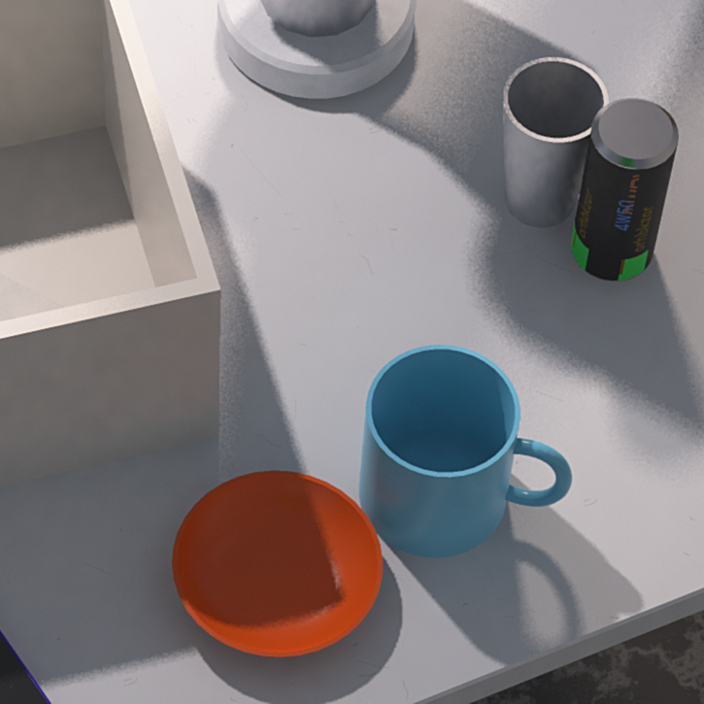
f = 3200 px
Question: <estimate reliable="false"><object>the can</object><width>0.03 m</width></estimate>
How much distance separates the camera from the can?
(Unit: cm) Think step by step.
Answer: Actual size ≈ 5.2 cm
Opposite edges: (581, 181), (665, 198)
Size in pixels = √((665 − 581)² + (198 − 181)²) = 86 px
Depth = focal length × actual size ÷ size in pixels = 3200 × 5.2 ÷ 86 = 193.5 cm
